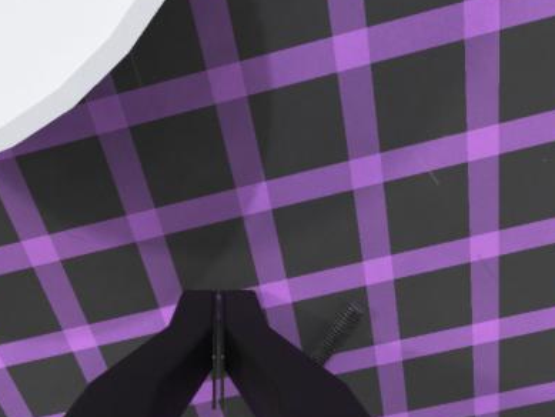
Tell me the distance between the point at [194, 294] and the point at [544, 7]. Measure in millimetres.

105 millimeters

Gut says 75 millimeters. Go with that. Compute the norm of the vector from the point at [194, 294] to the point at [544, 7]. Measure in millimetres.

105 millimeters

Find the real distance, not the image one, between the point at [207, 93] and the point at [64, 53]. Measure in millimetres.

38 millimeters

